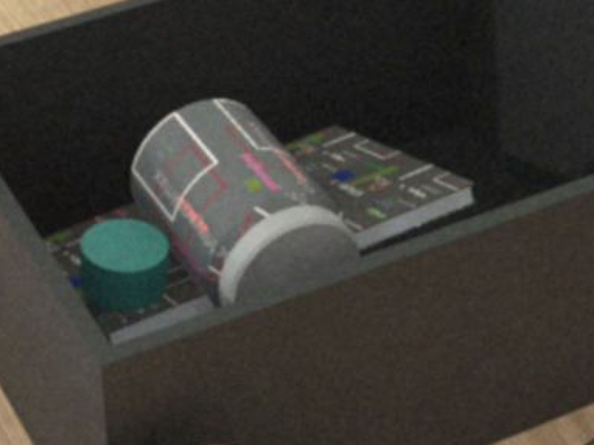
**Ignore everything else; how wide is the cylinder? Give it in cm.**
About 4.3 cm.

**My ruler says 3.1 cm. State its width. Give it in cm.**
3.1 cm.

